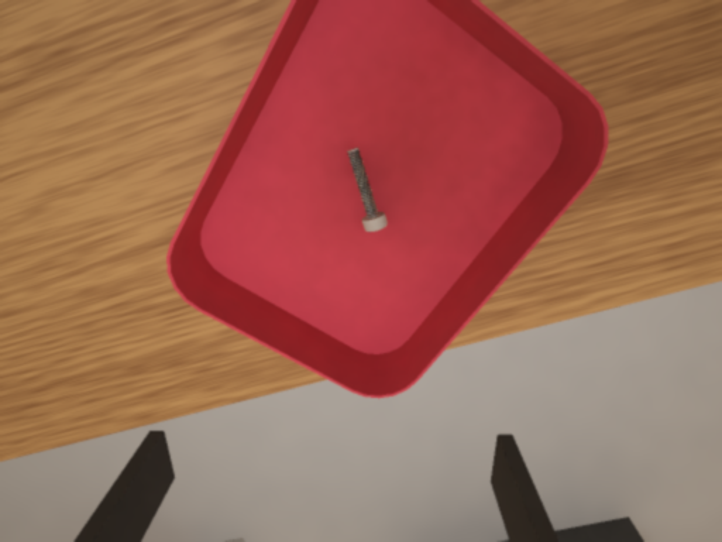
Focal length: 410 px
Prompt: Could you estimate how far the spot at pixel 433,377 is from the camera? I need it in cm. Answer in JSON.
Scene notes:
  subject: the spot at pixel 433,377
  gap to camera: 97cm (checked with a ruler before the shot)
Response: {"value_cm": 97}

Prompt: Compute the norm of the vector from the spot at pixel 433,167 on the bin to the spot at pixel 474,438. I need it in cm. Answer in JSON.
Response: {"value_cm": 92.1}

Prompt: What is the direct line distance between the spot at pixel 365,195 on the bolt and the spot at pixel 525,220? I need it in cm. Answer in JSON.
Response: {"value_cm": 11.6}

